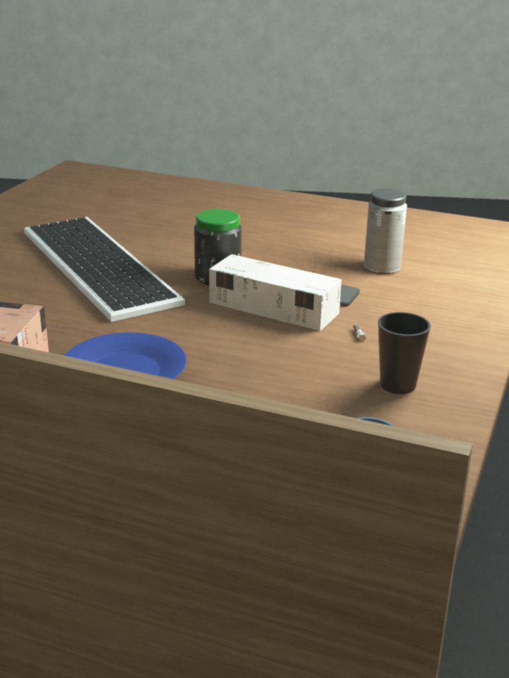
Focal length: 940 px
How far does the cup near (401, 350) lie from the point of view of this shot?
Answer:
1269 mm
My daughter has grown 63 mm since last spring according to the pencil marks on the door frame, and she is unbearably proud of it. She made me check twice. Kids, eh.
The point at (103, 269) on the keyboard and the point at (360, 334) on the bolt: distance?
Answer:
478 mm
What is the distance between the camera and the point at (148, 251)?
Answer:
1753 mm
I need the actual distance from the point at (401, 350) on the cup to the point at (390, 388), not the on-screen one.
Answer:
69 mm
